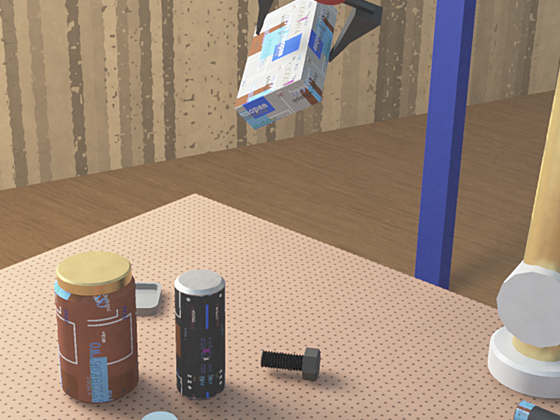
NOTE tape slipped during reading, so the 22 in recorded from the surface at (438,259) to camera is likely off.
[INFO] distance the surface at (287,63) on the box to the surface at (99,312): 14 in
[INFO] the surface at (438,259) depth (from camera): 115 in
